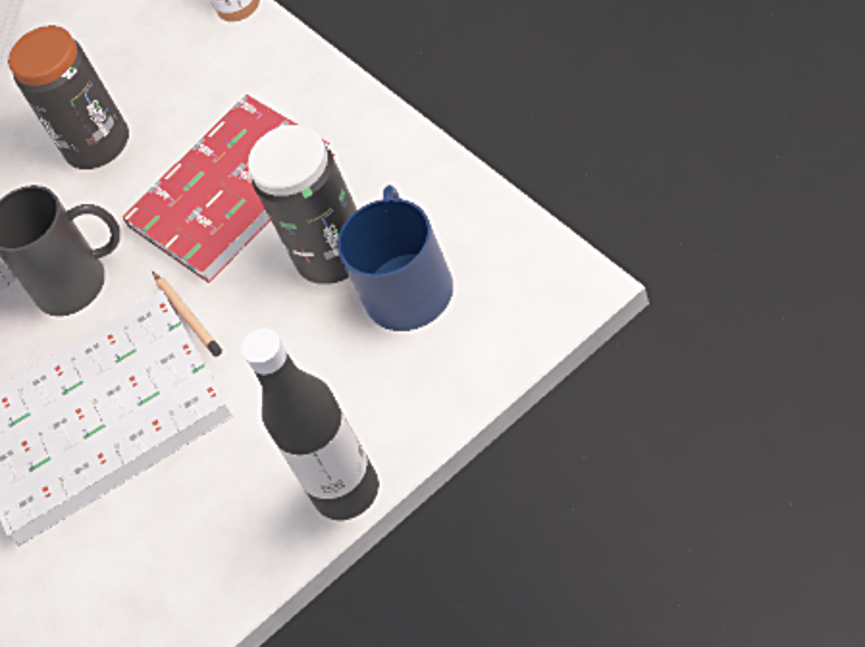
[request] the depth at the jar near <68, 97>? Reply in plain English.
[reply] It's 1.7 m away.
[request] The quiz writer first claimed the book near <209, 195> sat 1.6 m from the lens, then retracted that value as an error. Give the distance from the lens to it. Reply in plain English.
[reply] Somewhere near 1.7 m.
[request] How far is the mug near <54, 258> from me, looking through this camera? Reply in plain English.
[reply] Roughly 1.6 m.
